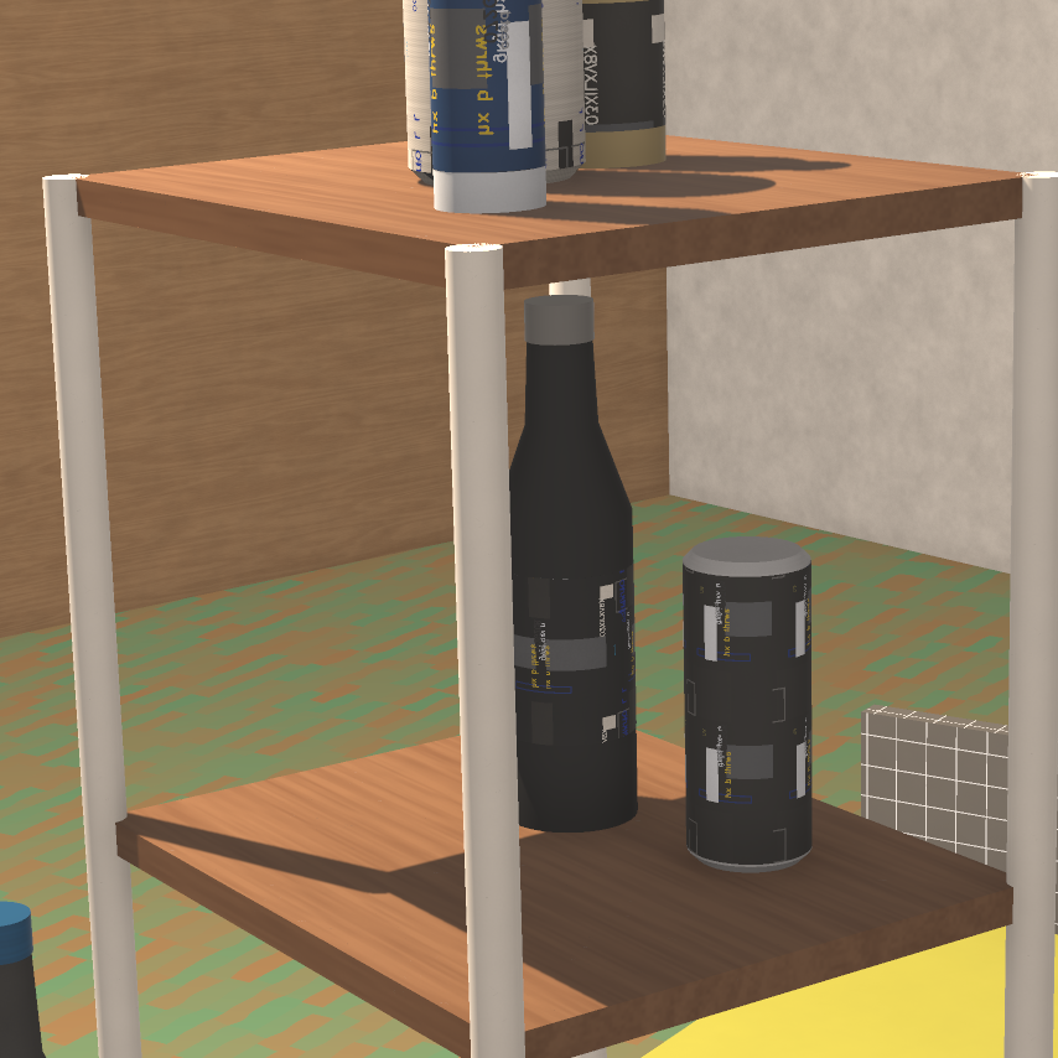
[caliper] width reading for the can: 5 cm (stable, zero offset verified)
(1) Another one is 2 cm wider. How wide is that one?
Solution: 7 cm
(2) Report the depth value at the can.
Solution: about 116 cm
